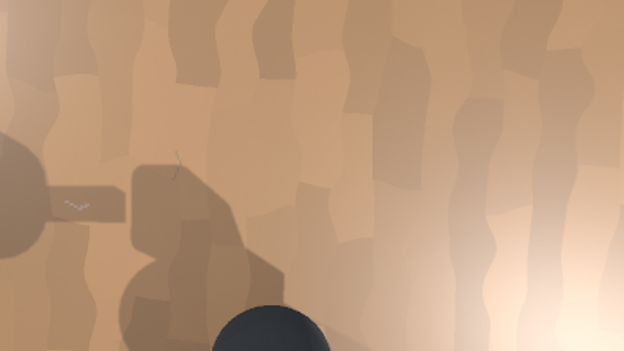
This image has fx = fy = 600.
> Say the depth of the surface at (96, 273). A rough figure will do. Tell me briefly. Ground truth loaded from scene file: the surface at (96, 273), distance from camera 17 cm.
17 cm from the camera.
